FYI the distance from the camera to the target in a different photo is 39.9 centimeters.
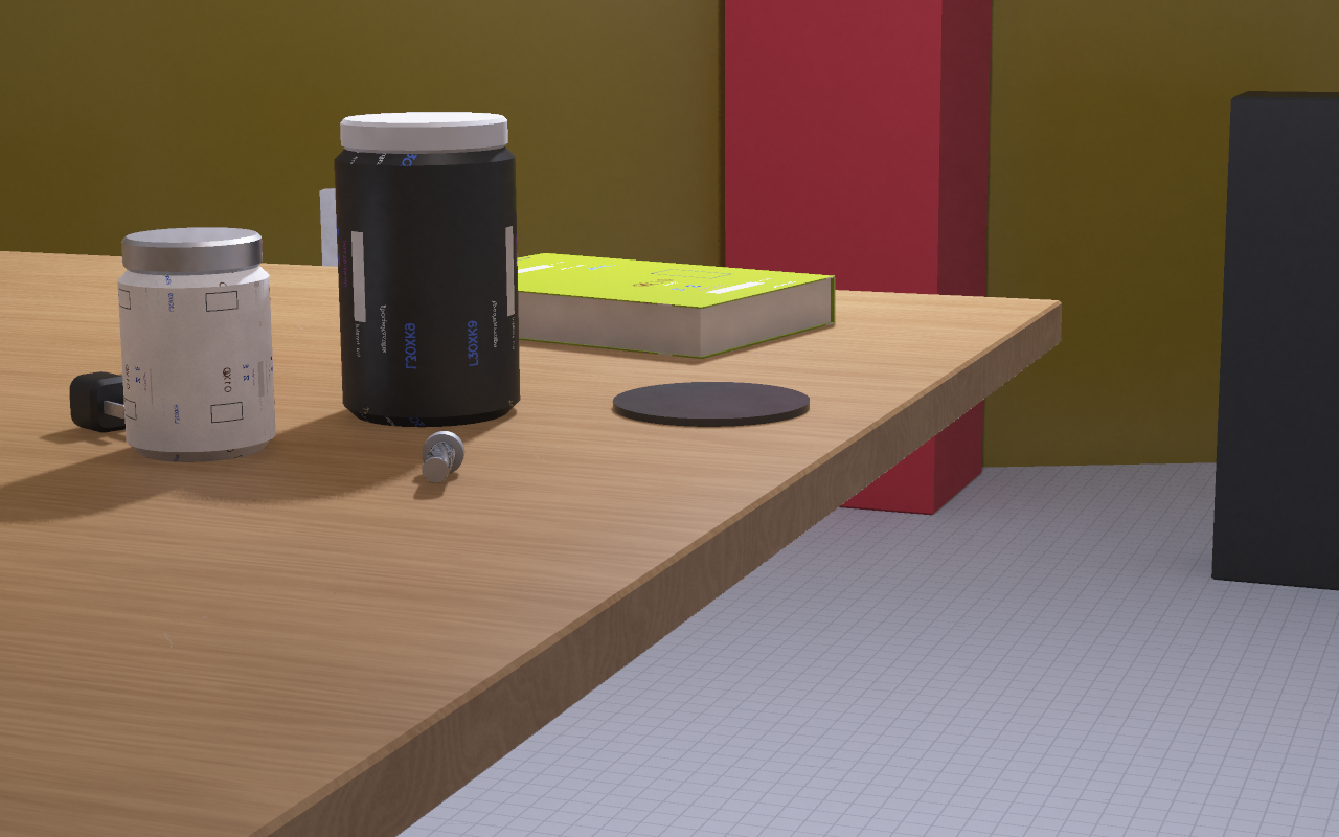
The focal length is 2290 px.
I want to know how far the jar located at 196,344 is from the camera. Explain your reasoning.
Real size: about 10.7 cm
Endpoints: (191, 228), (201, 461)
Size in pixels = sqrt((201 - 191)^2 + (461 - 228)^2) = 233 px
Distance from the camera = focal length * real size / size in pixels = 2290 * 10.7 / 233 = 105.2 cm
